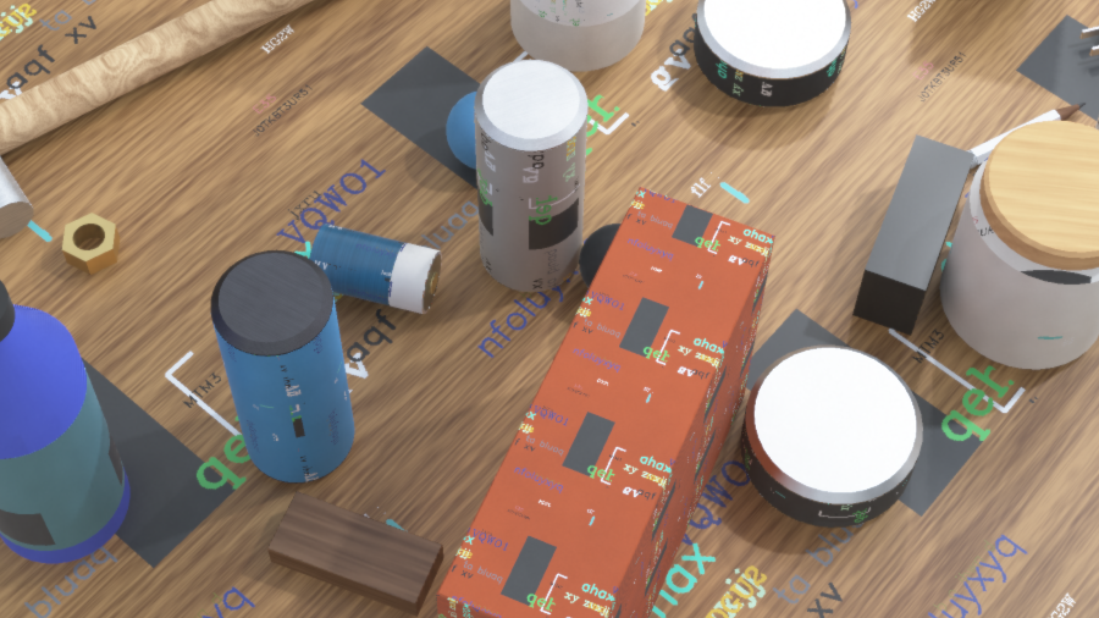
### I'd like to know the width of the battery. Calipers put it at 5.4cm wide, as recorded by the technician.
5.4cm

